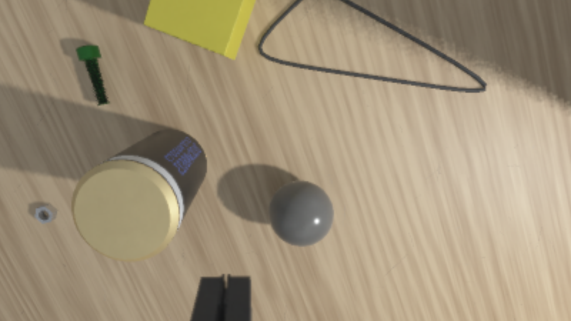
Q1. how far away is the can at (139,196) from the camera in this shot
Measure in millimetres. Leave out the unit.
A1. 197

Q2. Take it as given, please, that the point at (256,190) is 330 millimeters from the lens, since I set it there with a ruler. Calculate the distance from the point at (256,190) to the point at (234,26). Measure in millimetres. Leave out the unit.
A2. 163

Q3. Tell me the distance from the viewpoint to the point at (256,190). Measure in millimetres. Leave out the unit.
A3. 330

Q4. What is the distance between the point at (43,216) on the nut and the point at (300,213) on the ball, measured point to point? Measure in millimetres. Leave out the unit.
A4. 250

